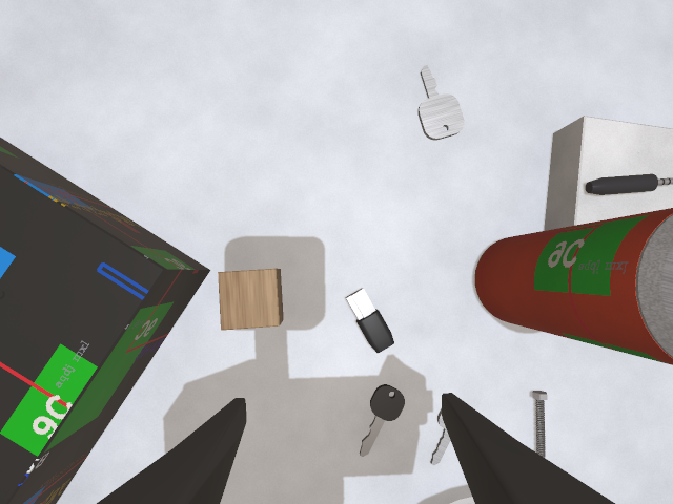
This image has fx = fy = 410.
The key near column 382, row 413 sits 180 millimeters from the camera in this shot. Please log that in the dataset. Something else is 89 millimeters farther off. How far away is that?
269 millimeters.
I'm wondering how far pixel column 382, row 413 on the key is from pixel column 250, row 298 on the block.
Approx. 77 millimeters.
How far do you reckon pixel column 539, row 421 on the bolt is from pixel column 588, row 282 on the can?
Approx. 103 millimeters.
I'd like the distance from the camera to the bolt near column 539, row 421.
Approx. 183 millimeters.
